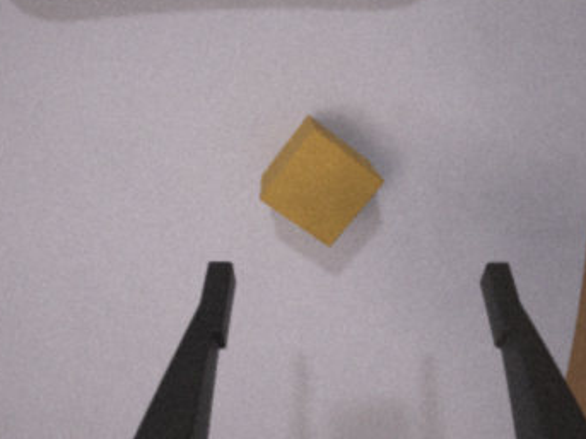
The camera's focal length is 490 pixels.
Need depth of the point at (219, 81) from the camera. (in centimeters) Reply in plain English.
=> The range from the camera to the point at (219, 81) is 25.6 centimeters.
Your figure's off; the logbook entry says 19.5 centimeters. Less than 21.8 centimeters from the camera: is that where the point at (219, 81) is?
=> yep
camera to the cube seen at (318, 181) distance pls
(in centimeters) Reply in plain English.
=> In camera coordinates, the cube seen at (318, 181) has a depth of 17.8 centimeters.
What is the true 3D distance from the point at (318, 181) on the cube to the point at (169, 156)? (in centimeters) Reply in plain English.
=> Straight-line distance, the point at (318, 181) on the cube to the point at (169, 156): 6.9 centimeters.
